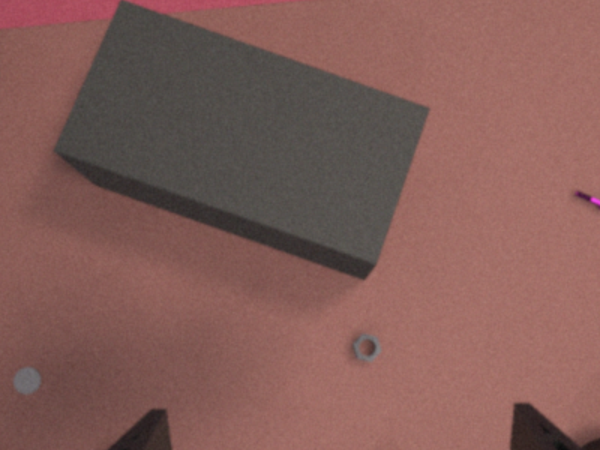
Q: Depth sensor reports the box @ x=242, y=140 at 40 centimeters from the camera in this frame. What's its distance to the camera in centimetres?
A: 40 centimeters
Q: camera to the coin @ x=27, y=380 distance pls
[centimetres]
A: 44.6 centimeters
